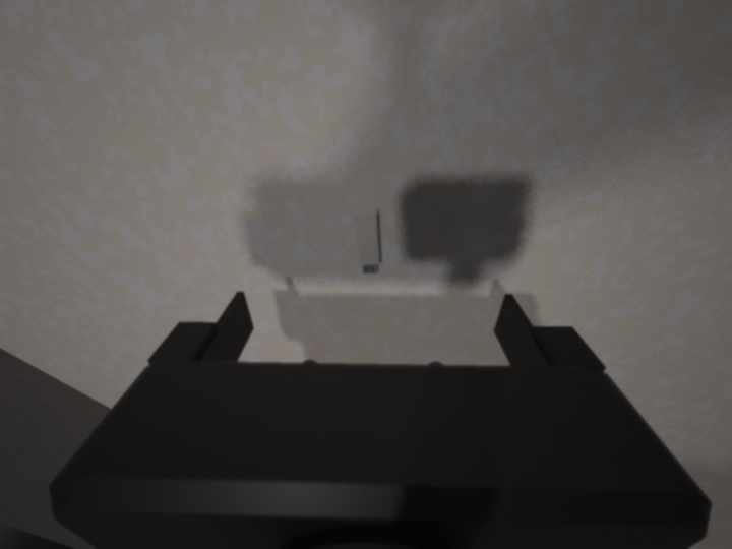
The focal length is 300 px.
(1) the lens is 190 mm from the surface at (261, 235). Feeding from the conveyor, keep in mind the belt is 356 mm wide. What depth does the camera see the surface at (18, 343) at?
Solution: approx. 250 mm
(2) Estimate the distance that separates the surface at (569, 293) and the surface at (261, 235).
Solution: approx. 210 mm
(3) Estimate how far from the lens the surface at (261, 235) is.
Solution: 190 mm
